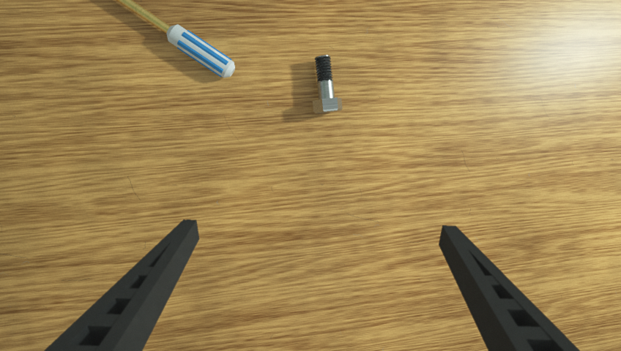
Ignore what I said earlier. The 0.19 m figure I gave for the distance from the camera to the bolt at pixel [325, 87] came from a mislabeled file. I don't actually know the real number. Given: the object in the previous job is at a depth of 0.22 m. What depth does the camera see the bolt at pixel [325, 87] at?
0.25 m

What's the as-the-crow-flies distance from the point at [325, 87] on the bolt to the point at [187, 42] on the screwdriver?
0.1 m

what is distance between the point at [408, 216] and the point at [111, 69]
0.24 m

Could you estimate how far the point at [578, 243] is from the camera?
0.31 m

